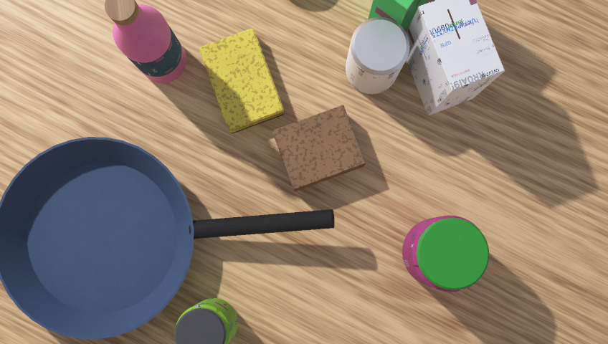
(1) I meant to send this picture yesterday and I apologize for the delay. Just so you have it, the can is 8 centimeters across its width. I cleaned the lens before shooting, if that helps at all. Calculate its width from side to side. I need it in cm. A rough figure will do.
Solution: 8 centimeters.
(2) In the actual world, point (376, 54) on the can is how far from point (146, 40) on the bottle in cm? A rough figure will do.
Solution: 32 centimeters.
